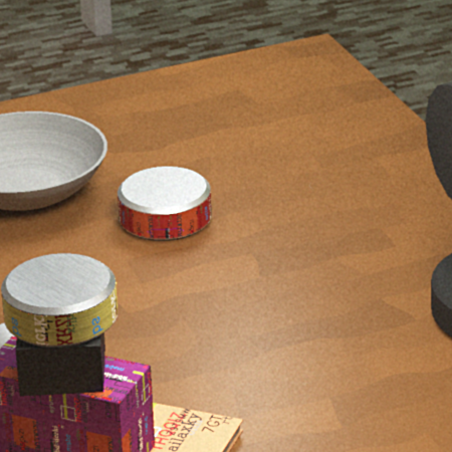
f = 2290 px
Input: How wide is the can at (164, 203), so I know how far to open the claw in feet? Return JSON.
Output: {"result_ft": 0.3}
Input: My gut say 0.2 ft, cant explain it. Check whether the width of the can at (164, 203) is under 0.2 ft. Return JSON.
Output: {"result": false}
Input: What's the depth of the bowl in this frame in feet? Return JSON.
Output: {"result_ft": 7.2}
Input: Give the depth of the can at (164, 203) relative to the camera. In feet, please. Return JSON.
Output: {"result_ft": 6.8}
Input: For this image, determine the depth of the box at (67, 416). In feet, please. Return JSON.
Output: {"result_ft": 5.7}
